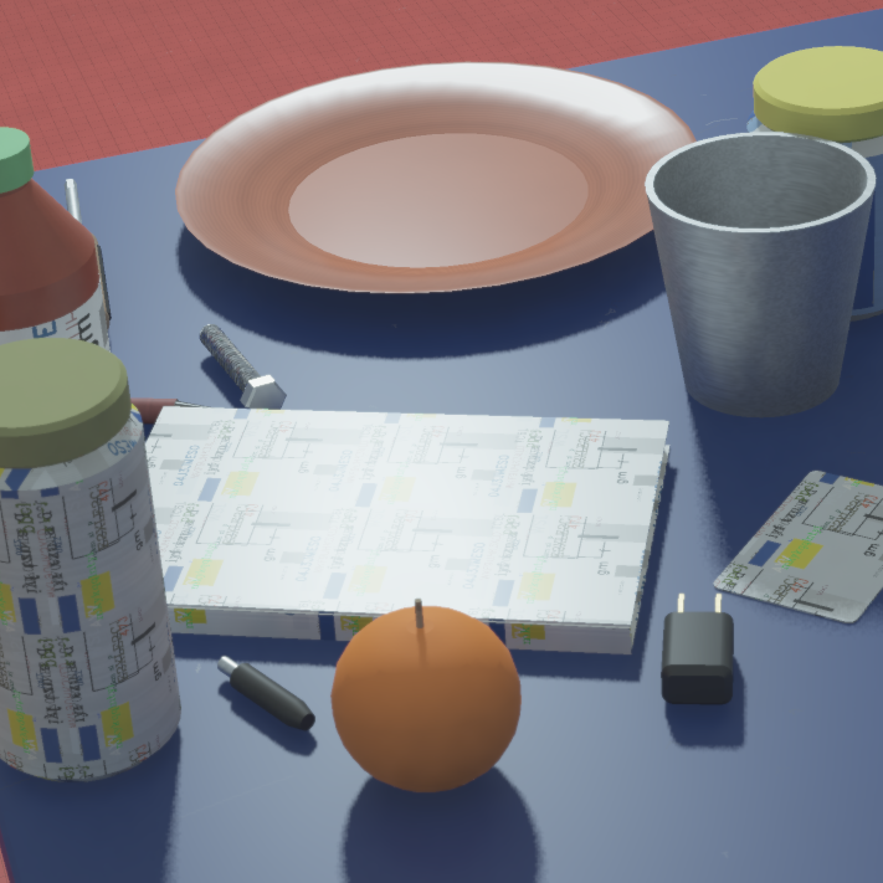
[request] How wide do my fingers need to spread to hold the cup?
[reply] Roughly 74 mm.
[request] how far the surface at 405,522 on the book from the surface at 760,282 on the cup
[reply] Roughly 162 mm.
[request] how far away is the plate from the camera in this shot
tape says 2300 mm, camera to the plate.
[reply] 2300 mm.
